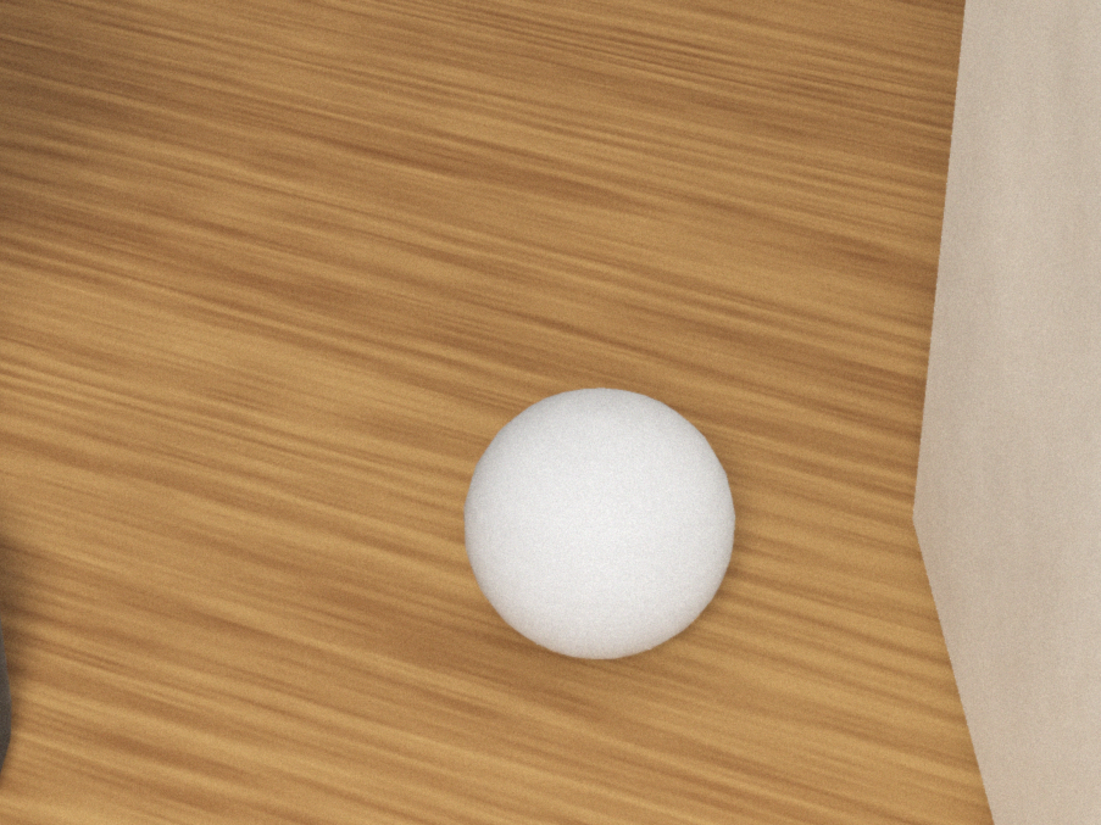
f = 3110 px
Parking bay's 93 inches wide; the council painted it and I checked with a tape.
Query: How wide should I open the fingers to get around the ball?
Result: Around 1.7 inches across.
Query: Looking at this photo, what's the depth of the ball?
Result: Around 18.9 inches.
